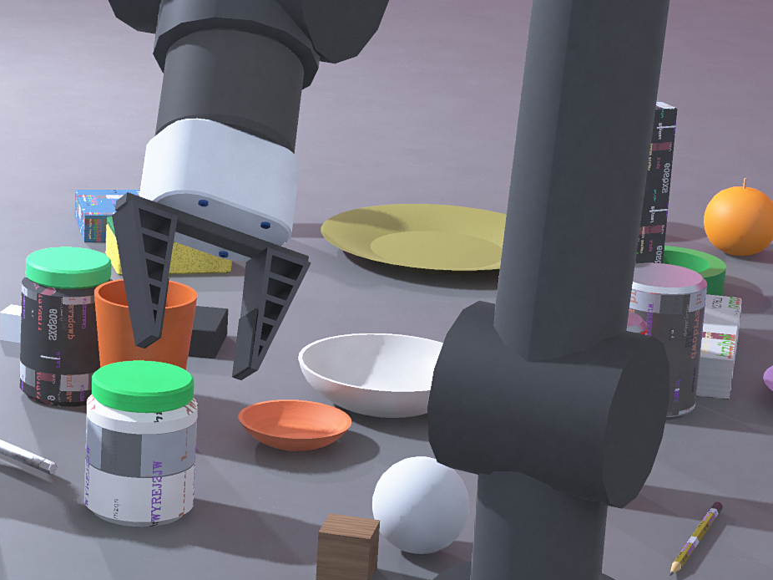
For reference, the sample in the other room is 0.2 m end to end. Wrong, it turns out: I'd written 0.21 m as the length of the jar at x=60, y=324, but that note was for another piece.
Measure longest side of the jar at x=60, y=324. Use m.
0.12 m

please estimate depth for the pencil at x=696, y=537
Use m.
1.94 m

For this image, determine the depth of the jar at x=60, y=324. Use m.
2.13 m

